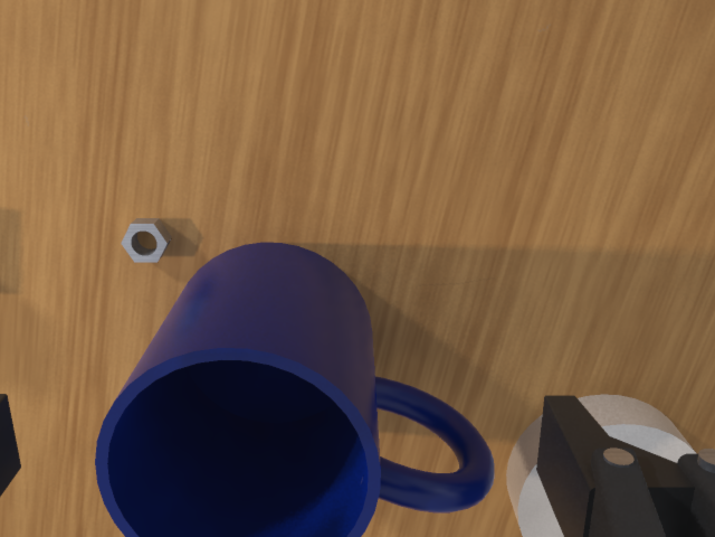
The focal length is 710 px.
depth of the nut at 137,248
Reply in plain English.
The range from the camera to the nut at 137,248 is 23 centimetres.
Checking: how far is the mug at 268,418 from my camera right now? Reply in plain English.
The camera is separated from the mug at 268,418 by 25 centimetres.
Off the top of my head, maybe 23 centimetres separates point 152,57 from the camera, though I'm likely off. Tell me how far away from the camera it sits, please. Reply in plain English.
Point 152,57 is at a depth of 21 centimetres.
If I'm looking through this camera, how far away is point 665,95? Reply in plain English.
The distance from the camera to point 665,95 is 21 centimetres.
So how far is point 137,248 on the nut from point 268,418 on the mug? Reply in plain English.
A straight line from point 137,248 on the nut to point 268,418 on the mug would be 7 centimetres long.
